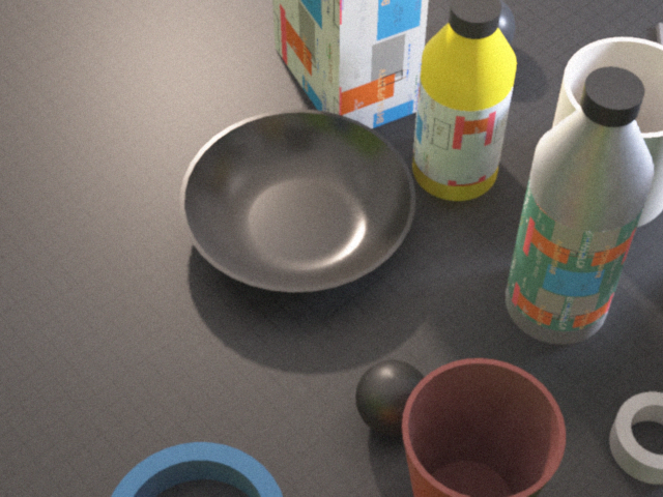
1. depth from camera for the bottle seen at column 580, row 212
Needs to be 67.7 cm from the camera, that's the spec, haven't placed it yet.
approximately 61.3 cm
